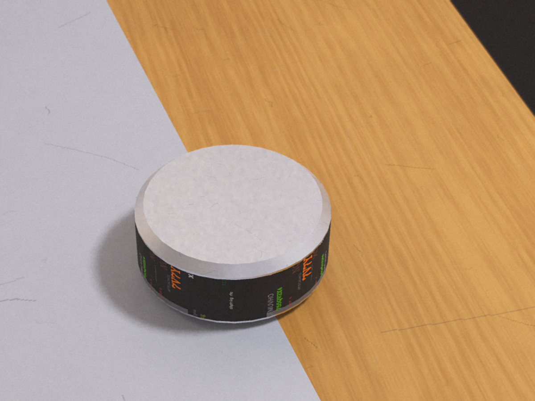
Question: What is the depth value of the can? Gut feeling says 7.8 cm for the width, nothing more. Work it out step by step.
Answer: Physical size ≈ 8.2 cm
Opposite edges: (135, 233), (329, 233)
Size in pixels = 329 − 135 = 194 px
Focal length ≈ 1140 px
Distance from the camera = focal length × physical size ÷ size in pixels = 1140 × 8.2 ÷ 194 = 48.2 cm
